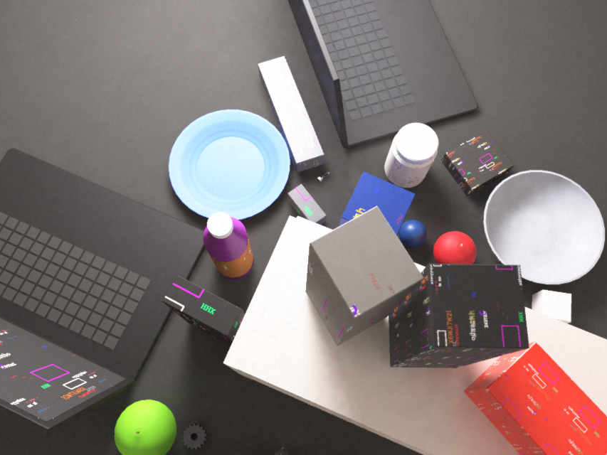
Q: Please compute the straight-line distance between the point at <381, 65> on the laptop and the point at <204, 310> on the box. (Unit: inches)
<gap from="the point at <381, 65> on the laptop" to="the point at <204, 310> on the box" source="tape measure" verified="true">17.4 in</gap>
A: 17.4 in
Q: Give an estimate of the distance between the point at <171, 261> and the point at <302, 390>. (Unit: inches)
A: 10.9 in
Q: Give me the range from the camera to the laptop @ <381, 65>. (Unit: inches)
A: 31.3 in
